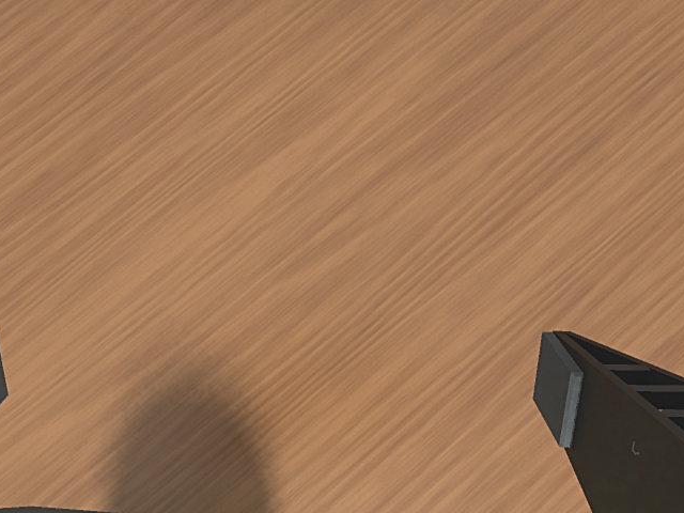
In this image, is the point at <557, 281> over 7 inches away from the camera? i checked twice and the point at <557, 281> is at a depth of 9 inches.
yep

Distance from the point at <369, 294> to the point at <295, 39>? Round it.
~4 inches

